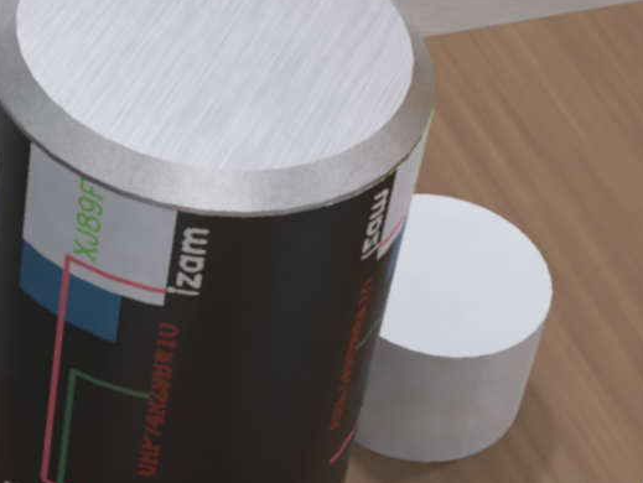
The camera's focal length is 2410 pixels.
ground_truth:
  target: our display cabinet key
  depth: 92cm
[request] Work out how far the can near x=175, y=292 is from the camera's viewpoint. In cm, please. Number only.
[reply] 34.2
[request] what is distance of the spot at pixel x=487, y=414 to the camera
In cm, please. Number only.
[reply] 45.7
